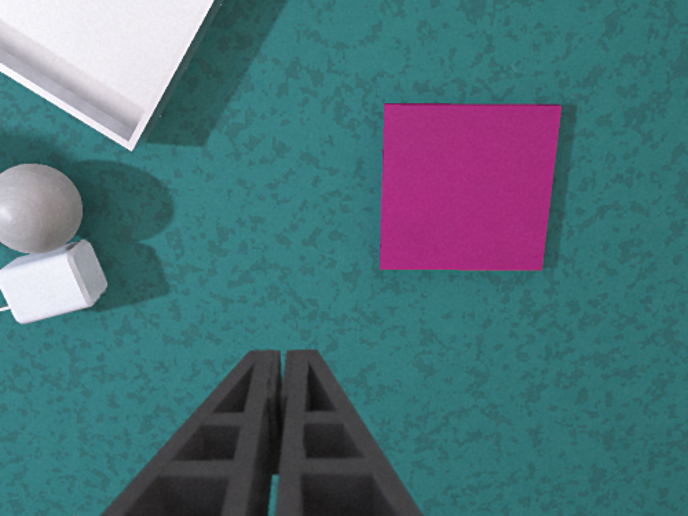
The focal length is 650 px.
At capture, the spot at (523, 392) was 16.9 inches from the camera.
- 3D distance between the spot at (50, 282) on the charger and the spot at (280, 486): 12.2 inches
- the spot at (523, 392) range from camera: 16.9 inches
